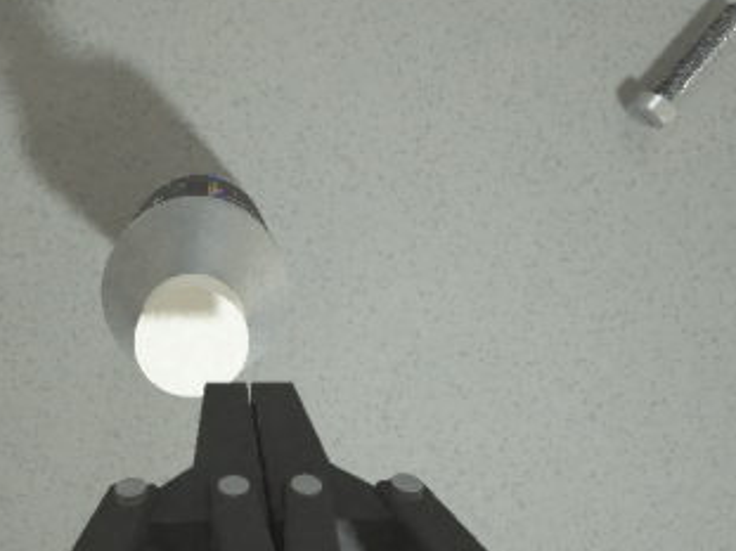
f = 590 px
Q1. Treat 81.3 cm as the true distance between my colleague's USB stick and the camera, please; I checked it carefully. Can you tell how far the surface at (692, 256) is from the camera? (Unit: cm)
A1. 34.7 cm.

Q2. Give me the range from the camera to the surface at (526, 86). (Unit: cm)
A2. 29.9 cm.

